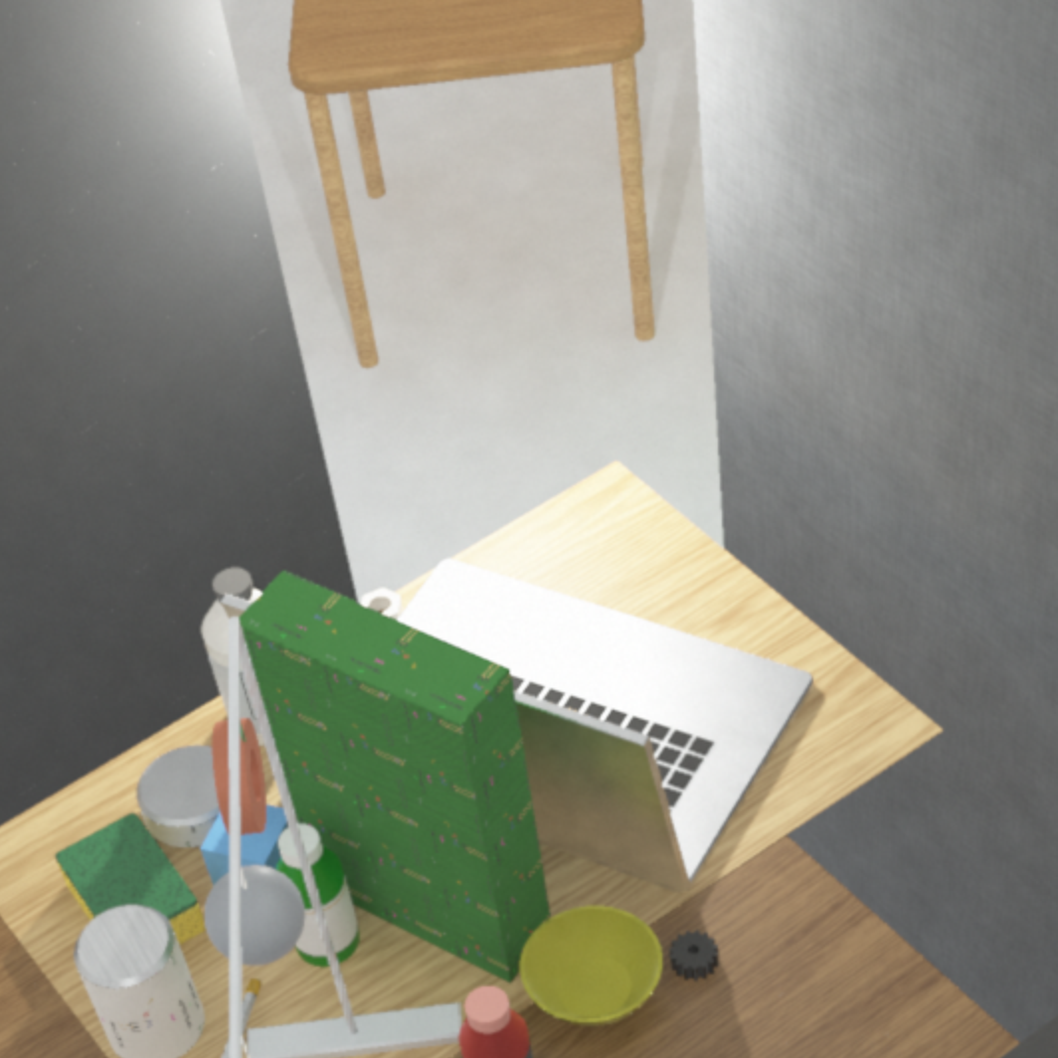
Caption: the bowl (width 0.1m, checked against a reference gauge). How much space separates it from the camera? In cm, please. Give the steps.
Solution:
Actual span = 10.0 cm (as stated)
Opposite edges: (531, 934), (648, 993)
Apparent span = √((648 - 531)² + (993 - 934)²) = 131 px
Focal length ≈ 2350 px
Depth = focal length · actual span / apparent span = 2350 · 10.0 / 131 = 179.4 cm
